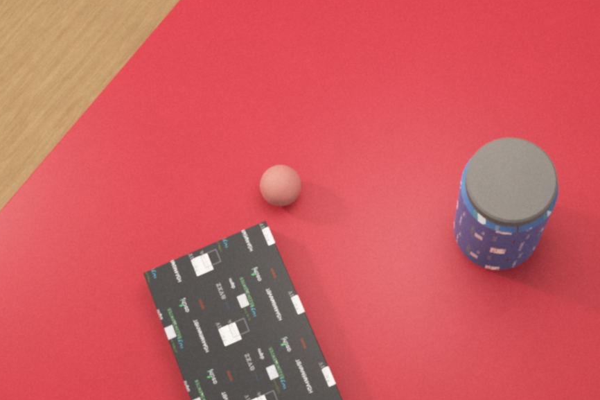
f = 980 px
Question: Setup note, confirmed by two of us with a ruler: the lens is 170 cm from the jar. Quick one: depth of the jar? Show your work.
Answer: Distance from the camera = 170.0 cm (as stated)
So the depth is 170.0 cm.
